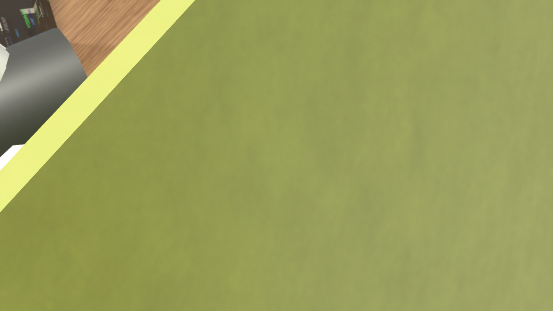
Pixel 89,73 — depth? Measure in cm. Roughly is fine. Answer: 176
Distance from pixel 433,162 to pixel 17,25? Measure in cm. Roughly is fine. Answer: 67
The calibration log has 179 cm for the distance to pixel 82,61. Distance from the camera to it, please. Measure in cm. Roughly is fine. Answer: 179
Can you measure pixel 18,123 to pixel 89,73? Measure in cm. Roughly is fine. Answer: 65
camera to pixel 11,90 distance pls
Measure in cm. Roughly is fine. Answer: 112
